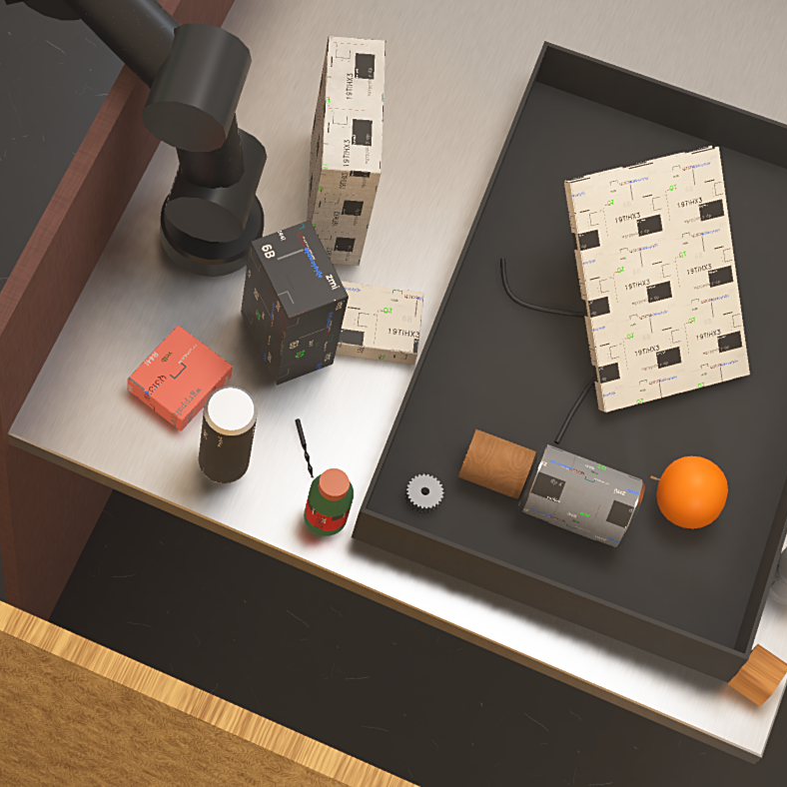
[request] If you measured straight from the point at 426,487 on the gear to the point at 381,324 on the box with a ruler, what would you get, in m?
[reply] About 0.19 metres
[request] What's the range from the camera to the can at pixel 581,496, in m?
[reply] About 2.15 metres
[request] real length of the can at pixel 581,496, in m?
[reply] About 0.11 metres
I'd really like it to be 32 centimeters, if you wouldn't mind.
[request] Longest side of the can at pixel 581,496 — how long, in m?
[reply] About 0.11 metres
